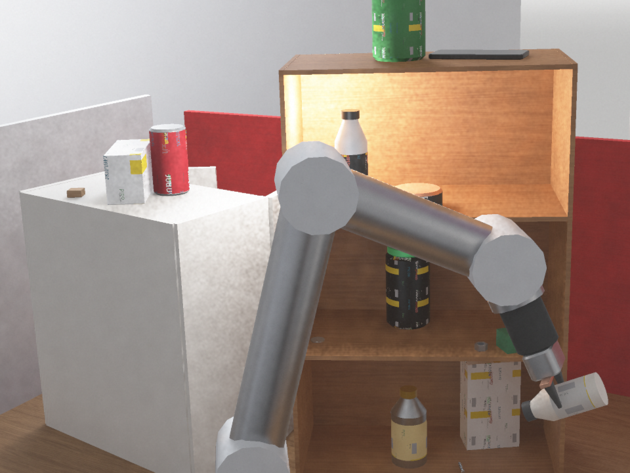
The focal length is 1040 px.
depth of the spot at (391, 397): 6.6 feet.
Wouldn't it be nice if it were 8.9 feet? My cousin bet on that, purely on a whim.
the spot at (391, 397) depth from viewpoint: 6.6 feet.
